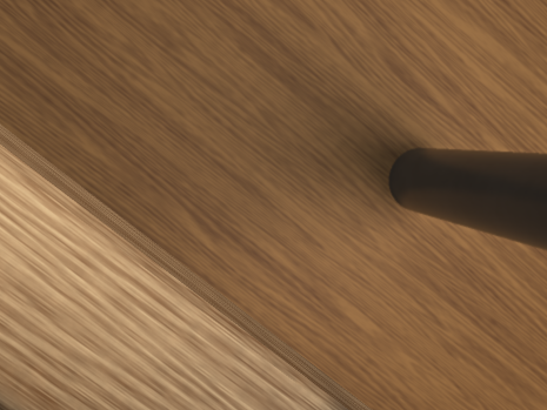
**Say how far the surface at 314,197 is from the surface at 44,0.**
44 centimeters

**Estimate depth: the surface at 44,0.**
85.6 centimeters

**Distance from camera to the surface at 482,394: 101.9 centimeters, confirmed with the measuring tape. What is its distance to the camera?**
101.9 centimeters

